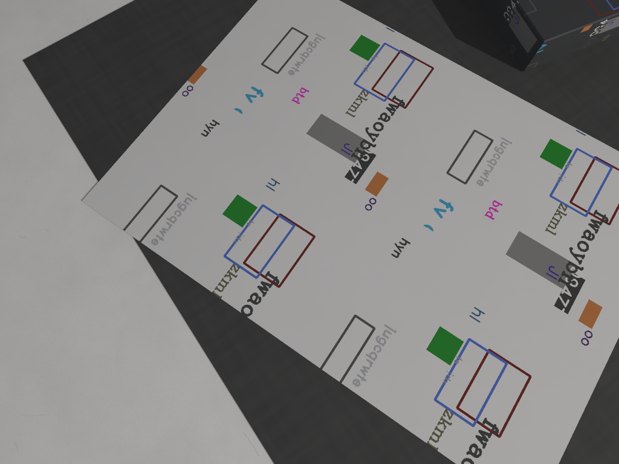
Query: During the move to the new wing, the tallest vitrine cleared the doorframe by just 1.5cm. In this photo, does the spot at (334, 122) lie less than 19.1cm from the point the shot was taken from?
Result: no
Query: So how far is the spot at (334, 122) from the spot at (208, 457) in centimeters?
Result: 20.4cm
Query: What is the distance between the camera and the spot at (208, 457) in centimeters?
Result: 24.1cm
